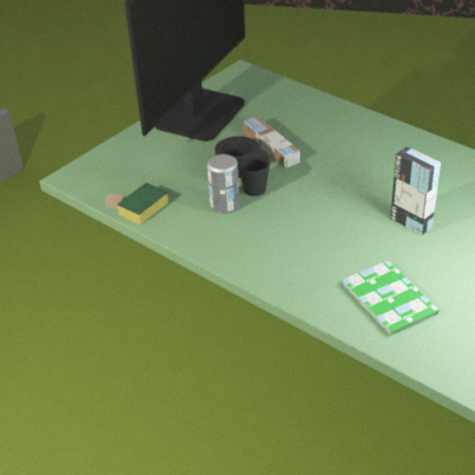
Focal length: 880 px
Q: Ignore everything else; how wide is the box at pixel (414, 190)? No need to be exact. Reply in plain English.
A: The box at pixel (414, 190) measures 0.1 m across.
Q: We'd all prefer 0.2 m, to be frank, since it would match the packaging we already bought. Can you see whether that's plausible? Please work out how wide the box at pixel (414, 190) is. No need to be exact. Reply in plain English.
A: The box at pixel (414, 190) has a width of 0.1 m.
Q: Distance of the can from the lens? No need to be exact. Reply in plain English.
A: The can has a depth from the camera of 1.9 m.
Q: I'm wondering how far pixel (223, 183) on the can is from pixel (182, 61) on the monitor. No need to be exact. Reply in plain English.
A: A straight line from pixel (182, 61) on the monitor to pixel (223, 183) on the can would be 0.4 m long.
